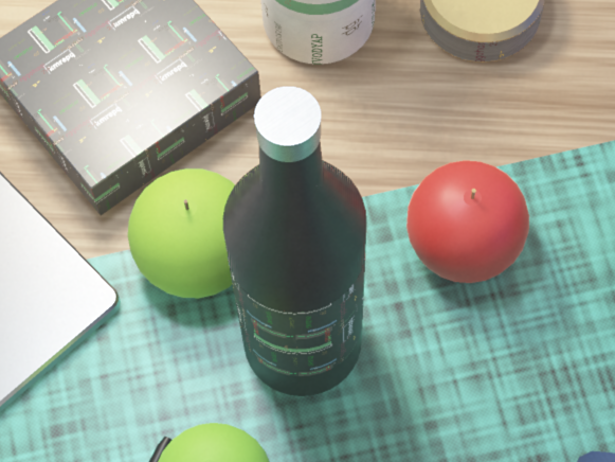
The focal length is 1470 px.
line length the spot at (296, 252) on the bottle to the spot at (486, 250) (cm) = 20
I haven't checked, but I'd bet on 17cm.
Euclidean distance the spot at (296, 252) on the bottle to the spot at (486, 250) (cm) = 20
